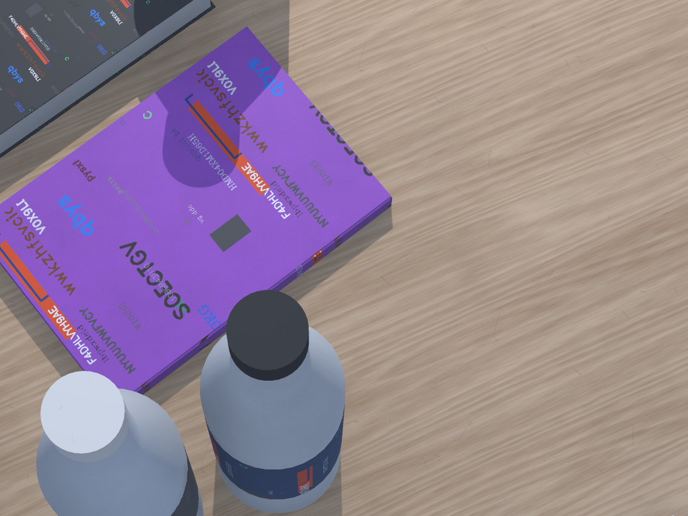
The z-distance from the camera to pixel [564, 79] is 93.8 cm.
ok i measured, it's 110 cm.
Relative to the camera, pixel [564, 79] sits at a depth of 110 cm.
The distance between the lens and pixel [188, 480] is 89.9 cm.
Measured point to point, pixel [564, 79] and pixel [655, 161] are 7.4 cm apart.
